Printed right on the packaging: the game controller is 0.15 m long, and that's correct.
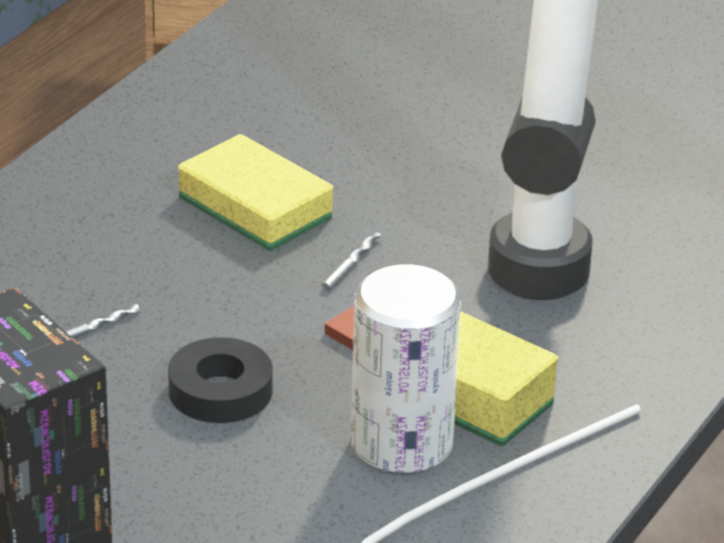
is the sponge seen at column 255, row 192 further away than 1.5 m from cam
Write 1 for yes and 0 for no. 1
